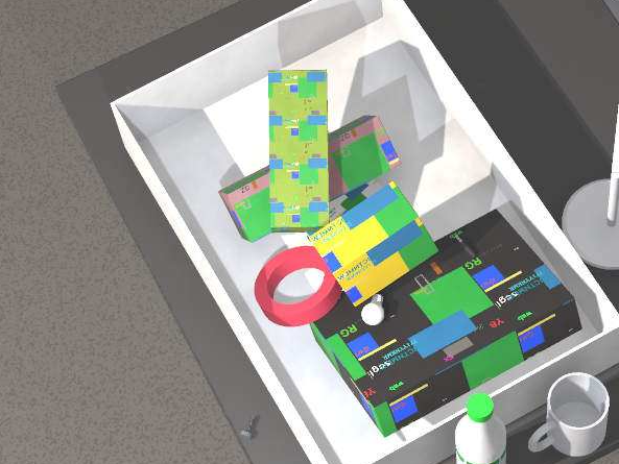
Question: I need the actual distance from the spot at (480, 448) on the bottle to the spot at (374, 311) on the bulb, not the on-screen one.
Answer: Estimated: 0.24 metres.

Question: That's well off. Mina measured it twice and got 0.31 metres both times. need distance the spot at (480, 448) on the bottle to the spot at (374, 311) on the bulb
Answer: I get 0.31 metres.

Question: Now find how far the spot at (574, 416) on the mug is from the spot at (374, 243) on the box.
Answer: I get 0.44 metres.

